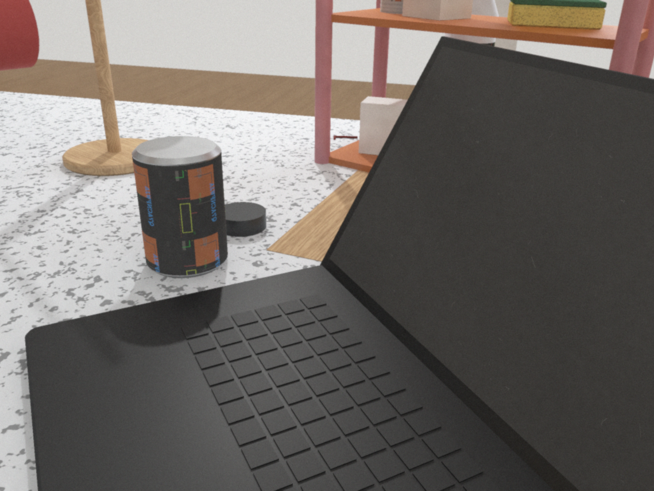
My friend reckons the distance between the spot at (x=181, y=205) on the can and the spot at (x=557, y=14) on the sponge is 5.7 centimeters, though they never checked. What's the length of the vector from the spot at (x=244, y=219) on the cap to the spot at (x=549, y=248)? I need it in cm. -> 33.3
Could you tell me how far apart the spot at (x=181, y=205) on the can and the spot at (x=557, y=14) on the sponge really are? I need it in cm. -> 46.4
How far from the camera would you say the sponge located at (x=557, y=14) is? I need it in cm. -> 65.3
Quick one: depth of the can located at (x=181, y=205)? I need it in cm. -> 49.7
